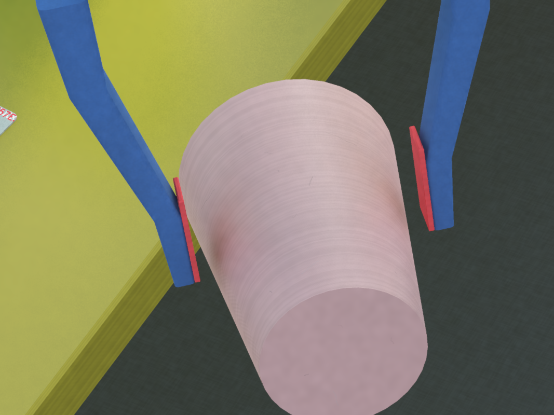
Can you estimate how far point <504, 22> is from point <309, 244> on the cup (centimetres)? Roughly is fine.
about 140 cm

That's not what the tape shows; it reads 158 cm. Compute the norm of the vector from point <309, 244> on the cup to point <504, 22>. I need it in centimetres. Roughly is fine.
158 cm

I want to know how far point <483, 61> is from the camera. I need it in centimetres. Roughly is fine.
about 232 cm

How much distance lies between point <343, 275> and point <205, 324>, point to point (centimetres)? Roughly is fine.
about 138 cm

